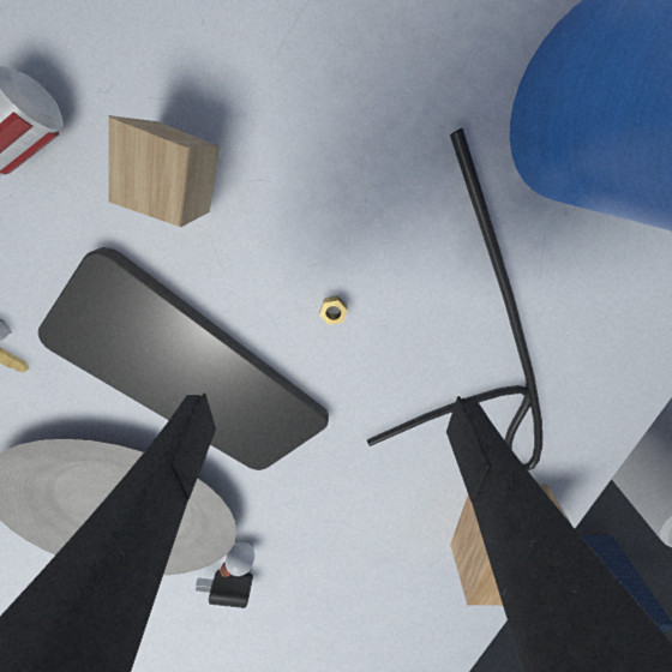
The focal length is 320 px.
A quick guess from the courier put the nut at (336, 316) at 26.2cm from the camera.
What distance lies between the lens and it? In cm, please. 16.9cm
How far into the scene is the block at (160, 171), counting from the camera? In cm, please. 10.8cm
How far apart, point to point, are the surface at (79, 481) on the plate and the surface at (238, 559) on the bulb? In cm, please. 14.1cm
